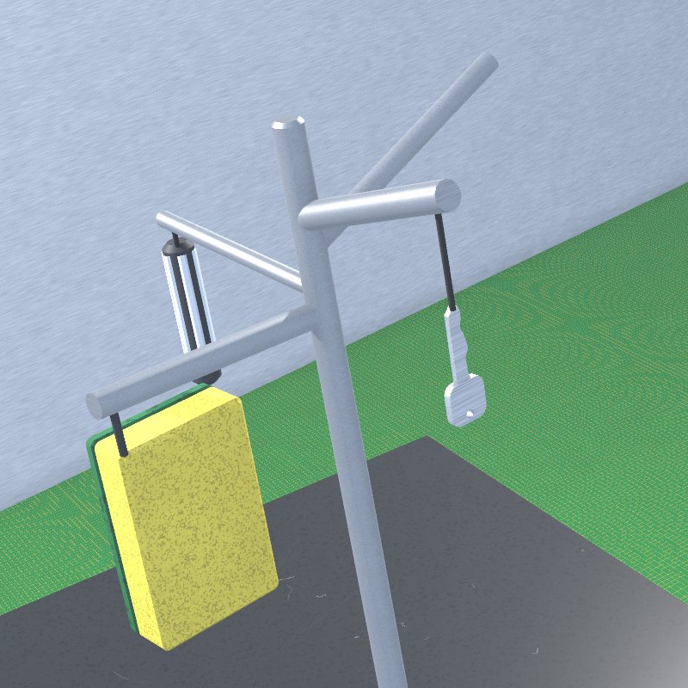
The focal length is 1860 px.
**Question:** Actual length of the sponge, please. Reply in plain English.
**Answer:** The true length of the sponge, not its pixel size, is 103 mm.

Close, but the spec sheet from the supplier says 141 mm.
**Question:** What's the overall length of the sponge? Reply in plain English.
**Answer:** The longest visible dimension of the sponge is 141 mm.

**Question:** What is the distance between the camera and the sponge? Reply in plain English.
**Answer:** Relative to the camera, the sponge sits at a depth of 1102 mm.

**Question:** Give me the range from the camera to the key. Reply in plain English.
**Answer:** The key has a depth from the camera of 1059 mm.

